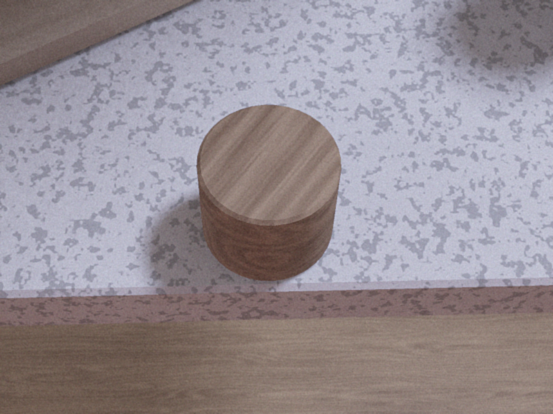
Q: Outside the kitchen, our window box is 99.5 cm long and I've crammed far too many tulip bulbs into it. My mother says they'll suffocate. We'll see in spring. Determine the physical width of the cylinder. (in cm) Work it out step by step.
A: Distance ≈ 28.9 cm
Edge pixels: (199, 192), (337, 192)
Size in pixels = 337 − 199 = 138 px
Focal length ≈ 930 px
Real size = distance × size in pixels ÷ focal length = 28.9 × 138 ÷ 930 = 4.3 cm
